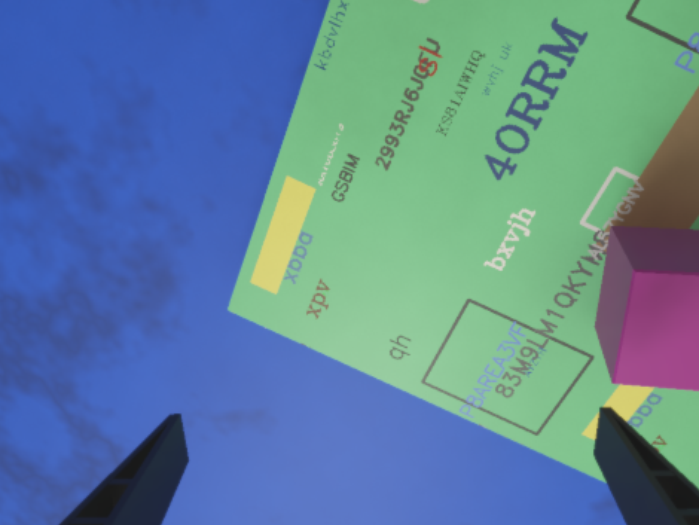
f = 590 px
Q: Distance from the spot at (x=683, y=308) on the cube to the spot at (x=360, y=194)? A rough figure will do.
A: 10 centimetres
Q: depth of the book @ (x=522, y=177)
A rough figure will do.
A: 17 centimetres
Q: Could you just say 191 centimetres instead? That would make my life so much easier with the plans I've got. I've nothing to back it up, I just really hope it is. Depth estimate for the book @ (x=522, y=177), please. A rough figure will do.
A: 17 centimetres
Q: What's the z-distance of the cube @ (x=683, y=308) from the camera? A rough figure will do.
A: 14 centimetres
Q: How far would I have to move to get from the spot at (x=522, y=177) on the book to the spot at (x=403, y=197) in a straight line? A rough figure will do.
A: 4 centimetres
